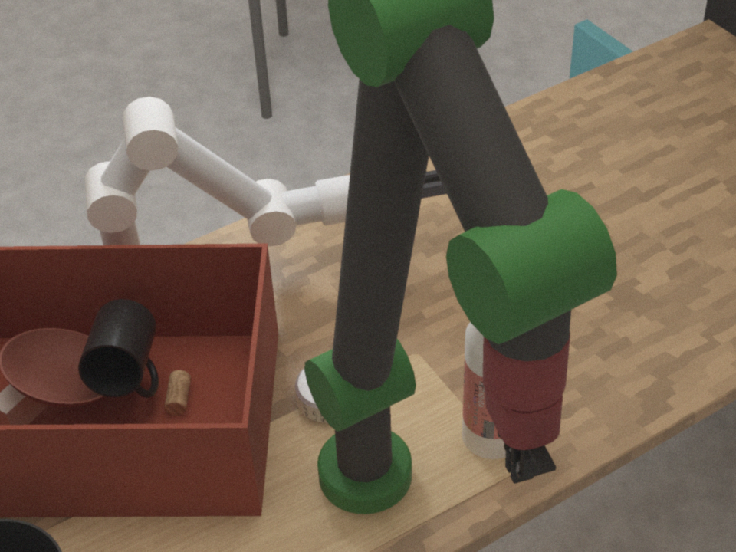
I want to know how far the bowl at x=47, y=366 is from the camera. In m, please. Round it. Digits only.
1.6

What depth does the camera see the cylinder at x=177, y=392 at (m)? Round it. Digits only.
1.6

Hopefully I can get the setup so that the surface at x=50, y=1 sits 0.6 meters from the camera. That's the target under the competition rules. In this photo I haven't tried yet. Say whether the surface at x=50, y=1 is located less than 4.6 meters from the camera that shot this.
Yes

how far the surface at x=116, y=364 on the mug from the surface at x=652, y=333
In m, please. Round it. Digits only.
0.7

